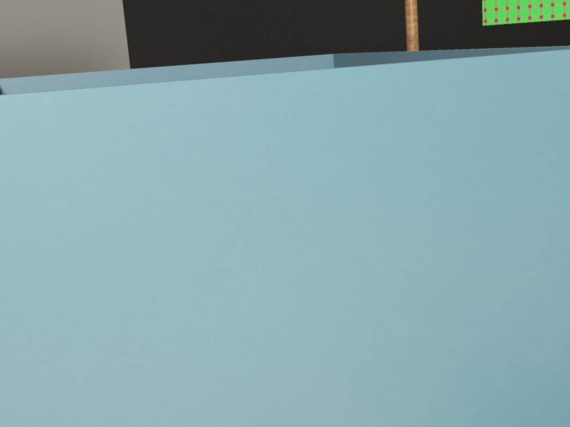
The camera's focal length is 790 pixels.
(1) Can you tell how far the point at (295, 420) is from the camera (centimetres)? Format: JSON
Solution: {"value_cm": 32.7}
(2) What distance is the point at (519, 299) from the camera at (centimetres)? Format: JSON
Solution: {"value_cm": 34.9}
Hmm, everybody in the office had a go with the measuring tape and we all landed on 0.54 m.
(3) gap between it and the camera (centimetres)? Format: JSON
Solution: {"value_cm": 54}
